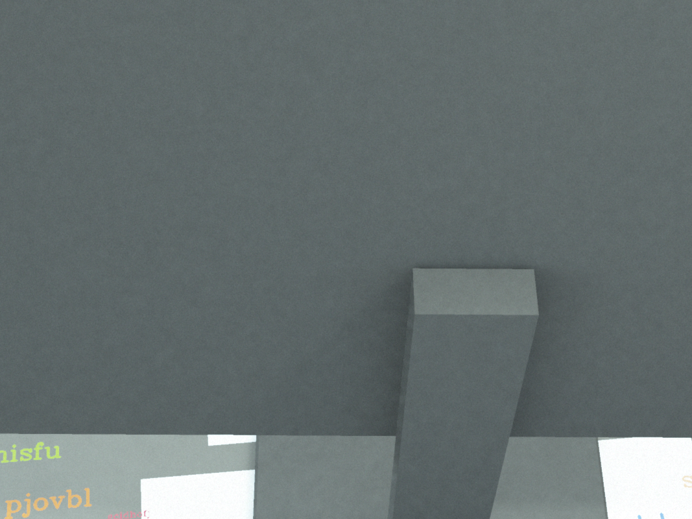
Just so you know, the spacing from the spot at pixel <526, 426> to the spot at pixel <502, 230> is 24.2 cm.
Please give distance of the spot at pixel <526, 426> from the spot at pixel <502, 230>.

24.2 cm.

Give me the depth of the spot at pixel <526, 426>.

100.1 cm.

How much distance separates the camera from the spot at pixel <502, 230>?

80.8 cm.

